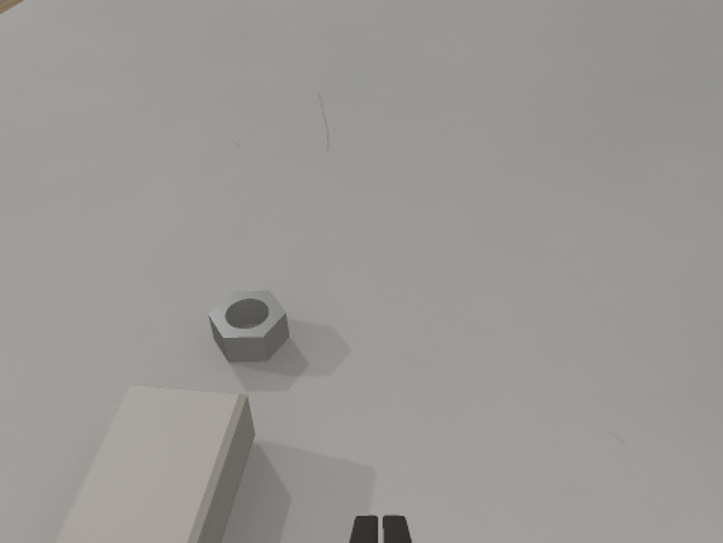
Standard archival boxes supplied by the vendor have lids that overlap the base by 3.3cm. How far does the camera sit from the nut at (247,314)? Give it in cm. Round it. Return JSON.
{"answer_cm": 18}

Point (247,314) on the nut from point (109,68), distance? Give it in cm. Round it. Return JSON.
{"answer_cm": 12}

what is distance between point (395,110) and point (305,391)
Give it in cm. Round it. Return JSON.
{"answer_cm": 10}

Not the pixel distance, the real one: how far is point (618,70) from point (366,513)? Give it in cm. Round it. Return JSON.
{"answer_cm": 16}

